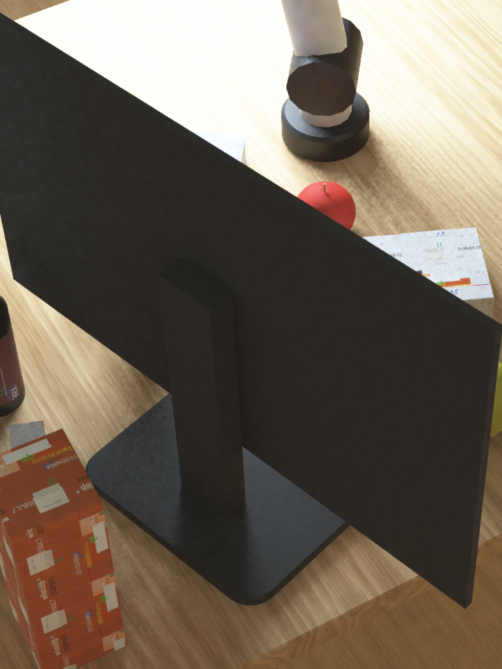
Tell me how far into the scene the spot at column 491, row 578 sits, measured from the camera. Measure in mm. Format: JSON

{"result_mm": 2303}

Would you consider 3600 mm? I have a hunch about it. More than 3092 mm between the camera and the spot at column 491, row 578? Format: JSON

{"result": false}

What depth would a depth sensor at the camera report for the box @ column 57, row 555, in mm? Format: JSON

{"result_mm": 1304}

